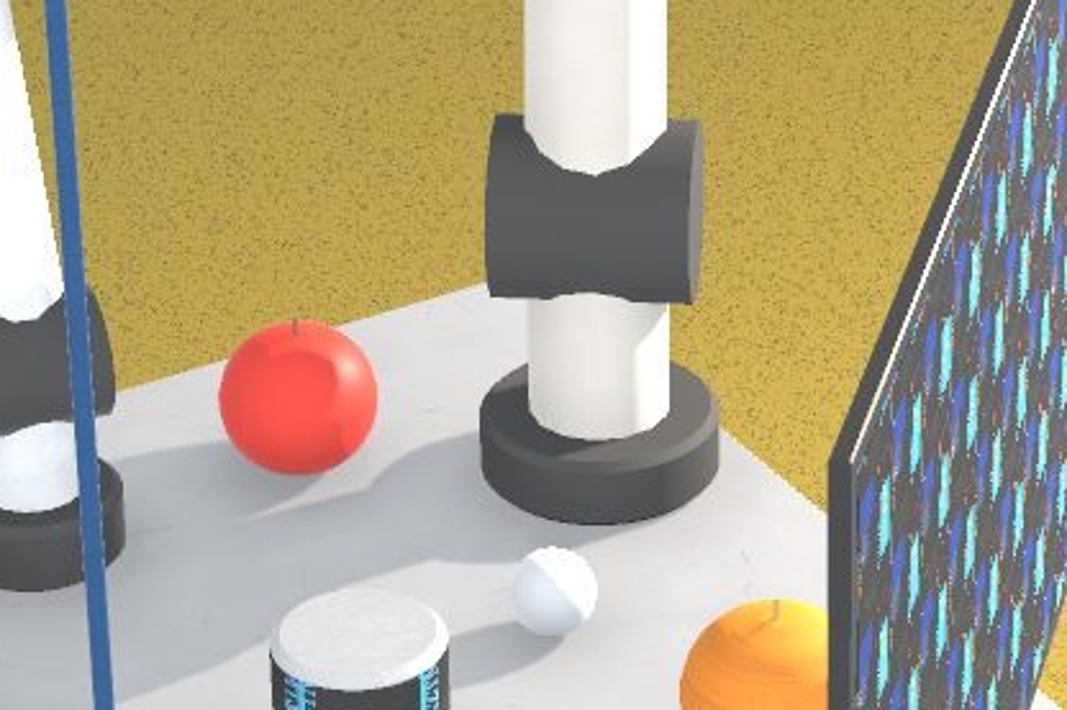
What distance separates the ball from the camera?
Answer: 239 cm.
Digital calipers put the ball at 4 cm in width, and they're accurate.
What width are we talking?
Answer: 4 cm.
